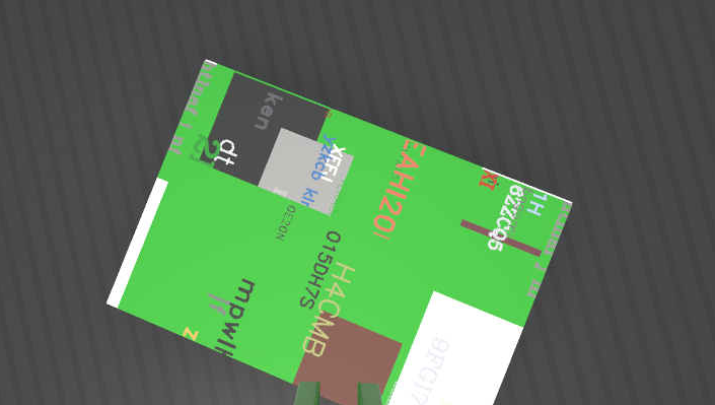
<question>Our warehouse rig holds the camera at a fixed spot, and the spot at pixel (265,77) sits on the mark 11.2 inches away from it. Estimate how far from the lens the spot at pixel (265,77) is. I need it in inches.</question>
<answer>11.2</answer>
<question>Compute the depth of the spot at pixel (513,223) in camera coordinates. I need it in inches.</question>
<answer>9.8</answer>
